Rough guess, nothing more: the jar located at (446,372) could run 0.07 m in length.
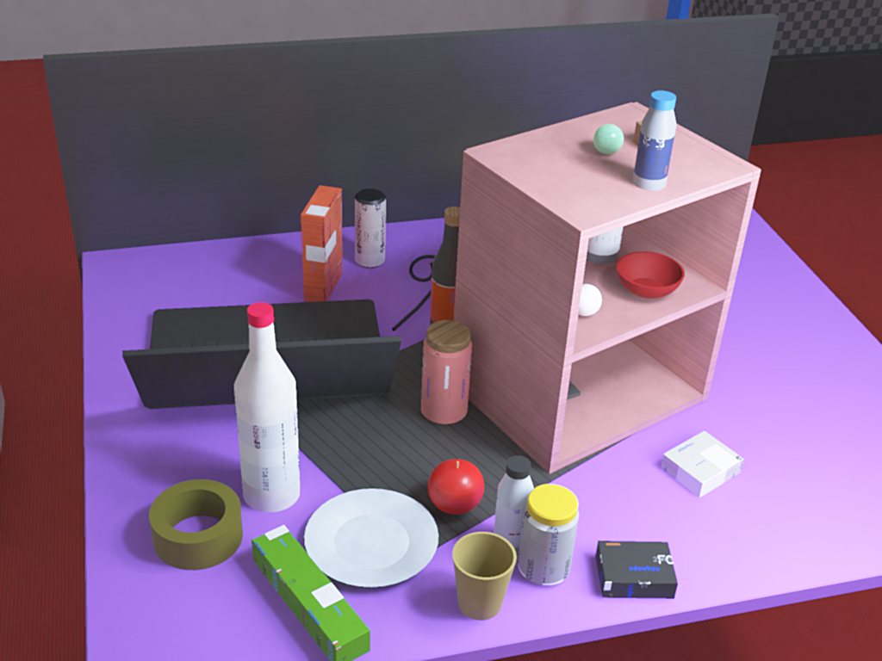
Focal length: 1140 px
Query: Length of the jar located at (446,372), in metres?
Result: 0.15
